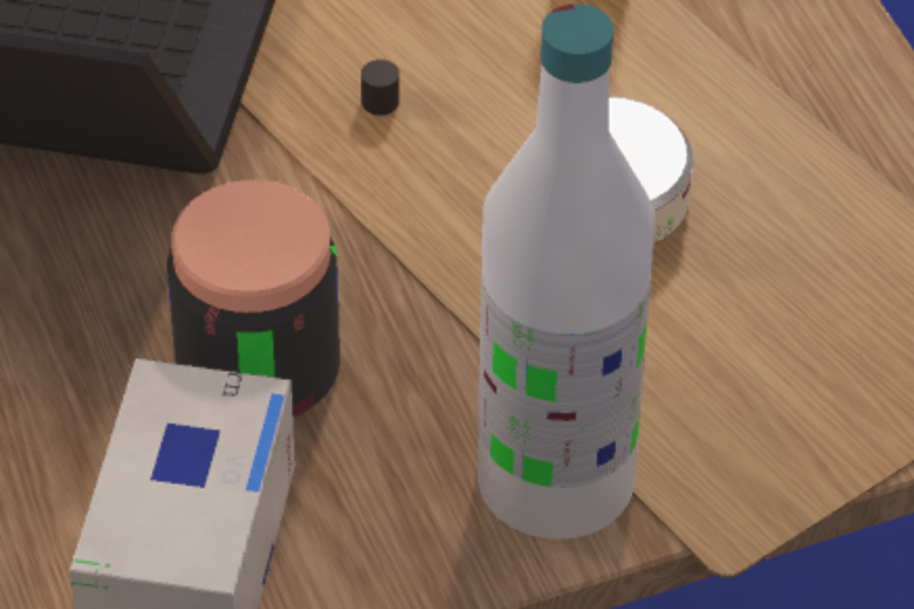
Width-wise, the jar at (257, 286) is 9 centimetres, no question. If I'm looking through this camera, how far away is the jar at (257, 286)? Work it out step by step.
Actual size = 9.0 cm (as stated)
Opposite edges: (170, 301), (337, 296)
Size in pixels = √((337 − 170)² + (301 − 296)²) = 167 px
Focal length ≈ 3290 px
Depth = focal length × actual size ÷ size in pixels = 3290 × 9.0 ÷ 167 = 177.3 cm
